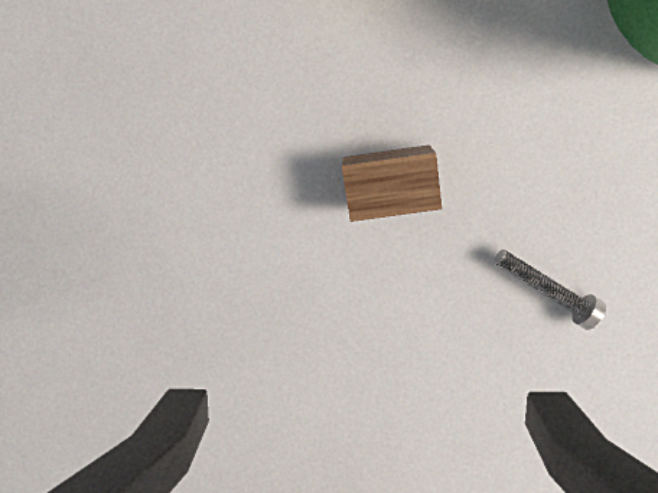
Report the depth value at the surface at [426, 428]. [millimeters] 294 mm from the camera.
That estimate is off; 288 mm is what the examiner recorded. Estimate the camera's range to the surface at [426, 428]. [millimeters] 288 mm from the camera.
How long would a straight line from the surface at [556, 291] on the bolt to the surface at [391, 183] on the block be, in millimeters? I get 88 mm.
